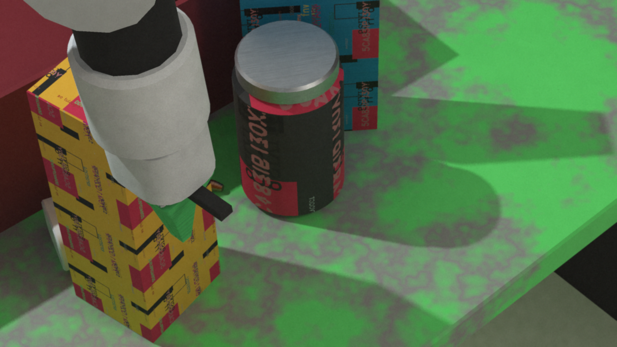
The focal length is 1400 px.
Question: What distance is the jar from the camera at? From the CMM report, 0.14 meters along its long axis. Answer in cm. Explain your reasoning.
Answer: True size: about 14.0 cm (from the question)
Opposite edges: (286, 20), (290, 215)
Apparent size = sqrt((290 - 286)^2 + (215 - 20)^2) = 195 px
Depth = focal length * true size / apparent size = 1400 * 14.0 / 195 = 100.5 cm
